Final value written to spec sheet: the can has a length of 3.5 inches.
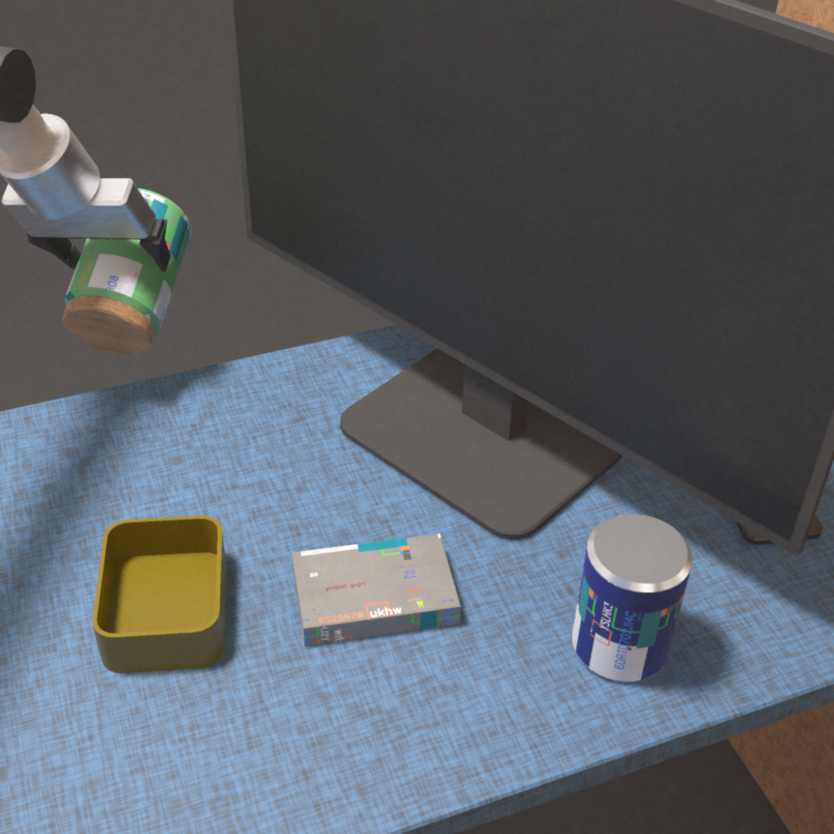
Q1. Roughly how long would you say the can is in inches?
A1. 3.5 inches

